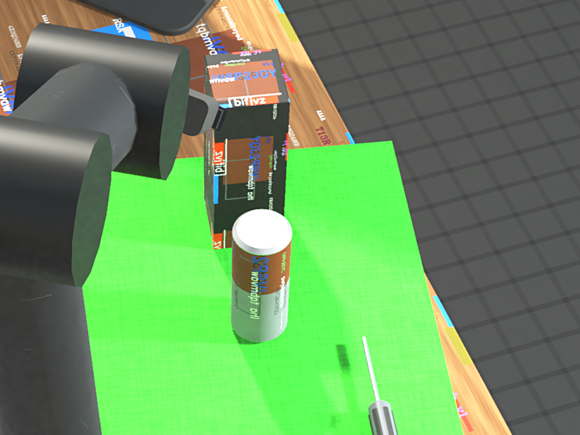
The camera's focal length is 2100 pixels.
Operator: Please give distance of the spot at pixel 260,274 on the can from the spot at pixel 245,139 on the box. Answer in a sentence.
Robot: I'd say 13 cm.
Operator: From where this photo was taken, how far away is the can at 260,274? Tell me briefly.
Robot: 187 cm or so.
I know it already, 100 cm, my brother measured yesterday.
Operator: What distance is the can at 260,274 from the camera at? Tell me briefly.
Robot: Depth: 100 cm.
